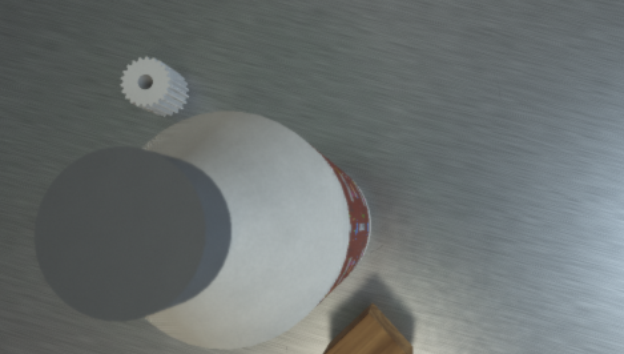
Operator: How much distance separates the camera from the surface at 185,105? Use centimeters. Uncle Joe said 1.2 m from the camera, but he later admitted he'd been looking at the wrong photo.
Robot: Looks like 27.5 centimetres.
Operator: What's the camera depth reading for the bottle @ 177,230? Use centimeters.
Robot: Close to 9.1 centimetres.
